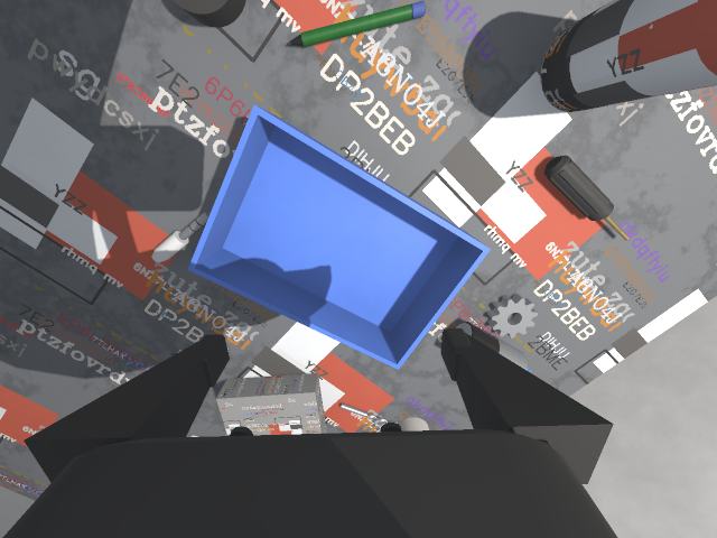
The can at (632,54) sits 14 cm from the camera.
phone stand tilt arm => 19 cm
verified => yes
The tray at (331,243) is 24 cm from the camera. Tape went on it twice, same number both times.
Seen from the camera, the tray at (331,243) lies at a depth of 24 cm.
